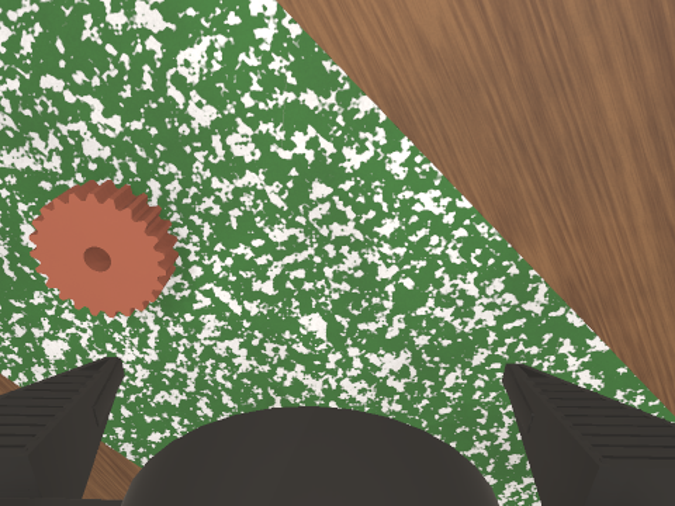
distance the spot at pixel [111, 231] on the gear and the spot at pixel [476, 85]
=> 14.1 centimetres
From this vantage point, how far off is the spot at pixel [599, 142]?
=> 18.3 centimetres
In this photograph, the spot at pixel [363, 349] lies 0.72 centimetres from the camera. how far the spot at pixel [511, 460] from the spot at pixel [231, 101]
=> 20.9 centimetres
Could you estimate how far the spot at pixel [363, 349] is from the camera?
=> 0.72 centimetres can't be right. It looks like about 22.6 centimetres.
